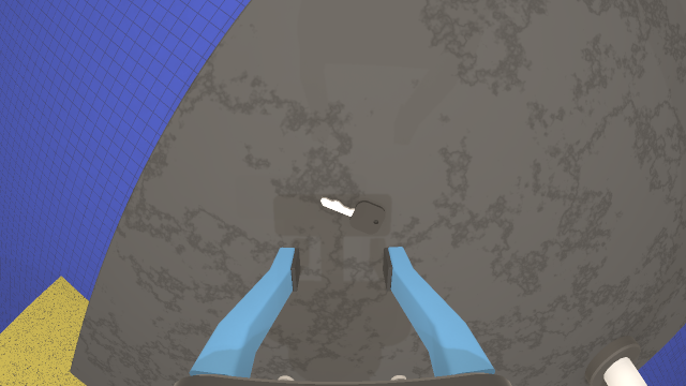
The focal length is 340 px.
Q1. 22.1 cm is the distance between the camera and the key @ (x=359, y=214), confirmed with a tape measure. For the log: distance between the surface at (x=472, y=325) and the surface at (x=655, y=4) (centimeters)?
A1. I get 30.6 cm.

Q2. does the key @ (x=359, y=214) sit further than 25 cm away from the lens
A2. no

